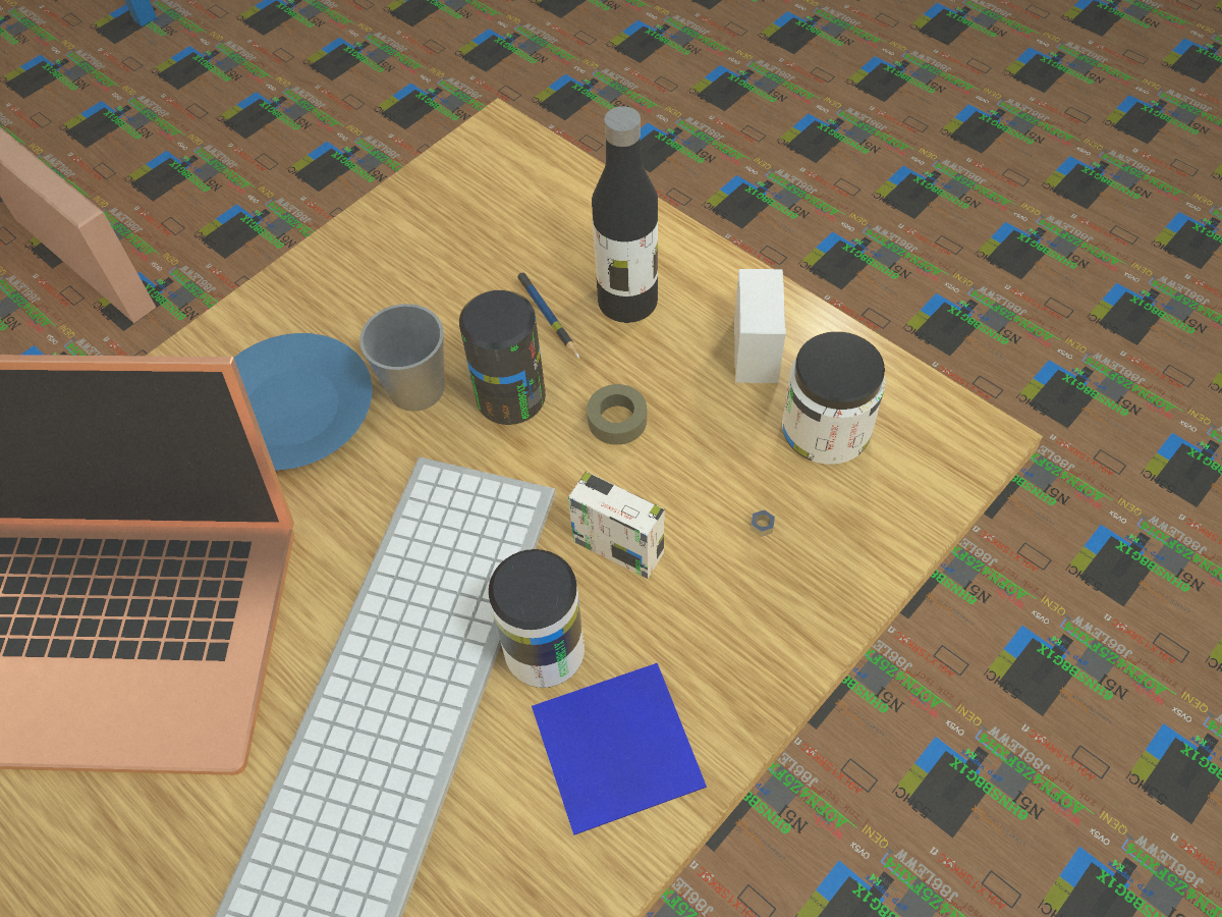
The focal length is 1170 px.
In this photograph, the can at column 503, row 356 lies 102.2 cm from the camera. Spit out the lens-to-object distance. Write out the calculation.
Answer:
Depth ≈ 102.2 cm (given)
There's nothing to calculate: the depth is 102.2 cm.
